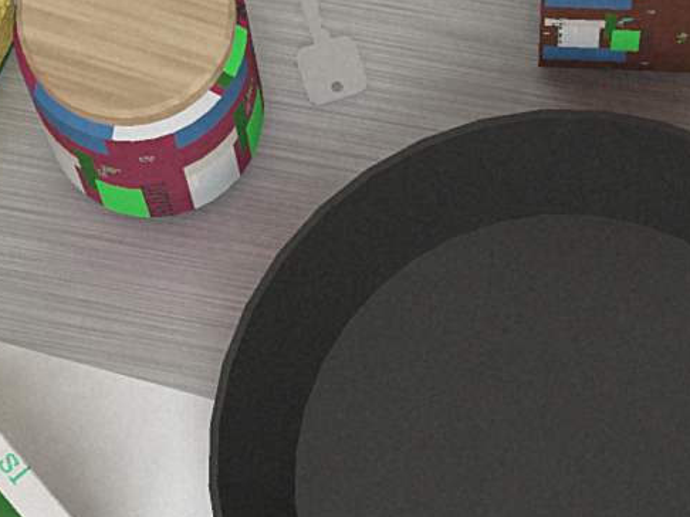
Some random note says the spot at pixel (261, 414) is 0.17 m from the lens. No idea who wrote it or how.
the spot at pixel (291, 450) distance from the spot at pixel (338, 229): 0.08 m.
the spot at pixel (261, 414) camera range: 1.49 m.
